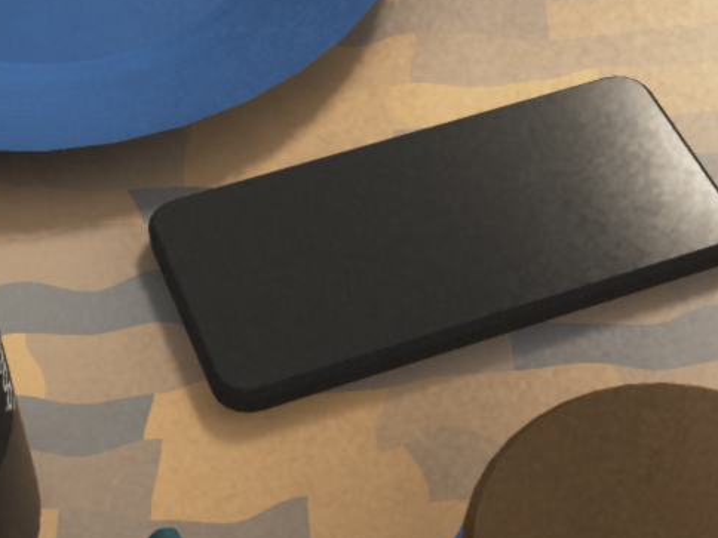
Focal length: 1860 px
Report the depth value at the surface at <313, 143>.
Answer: 50.2 cm, roughly.
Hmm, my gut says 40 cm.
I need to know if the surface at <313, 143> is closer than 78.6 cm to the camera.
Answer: yes
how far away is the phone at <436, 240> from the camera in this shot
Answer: About 46.7 cm from the camera.
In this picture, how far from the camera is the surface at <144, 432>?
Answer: The camera is 44 cm from the surface at <144, 432>.
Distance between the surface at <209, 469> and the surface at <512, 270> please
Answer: About 9.1 cm.
